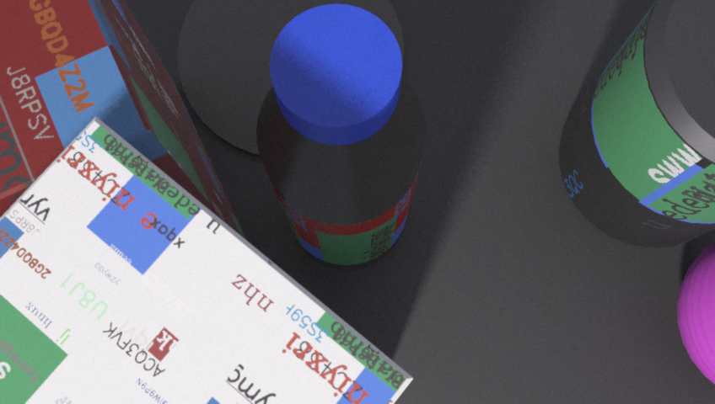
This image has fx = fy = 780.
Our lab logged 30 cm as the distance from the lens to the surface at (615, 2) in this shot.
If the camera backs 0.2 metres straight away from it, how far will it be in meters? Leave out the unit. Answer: 0.5
